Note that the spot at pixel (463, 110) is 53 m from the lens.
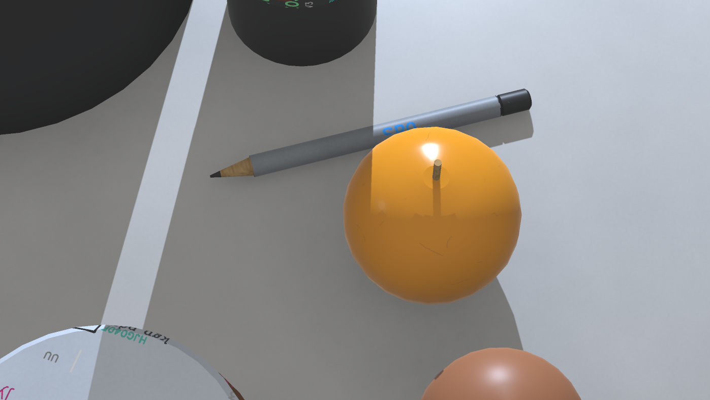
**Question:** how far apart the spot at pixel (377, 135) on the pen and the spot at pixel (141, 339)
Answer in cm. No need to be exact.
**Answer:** Around 20 cm.

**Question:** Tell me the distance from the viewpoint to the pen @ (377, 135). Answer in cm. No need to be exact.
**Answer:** Around 53 cm.

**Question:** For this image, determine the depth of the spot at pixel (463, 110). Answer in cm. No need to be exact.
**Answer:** I think there's been a mix-up: it looks like 53 cm, not 53 m.

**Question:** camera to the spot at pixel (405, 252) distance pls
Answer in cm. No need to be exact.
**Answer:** Around 46 cm.

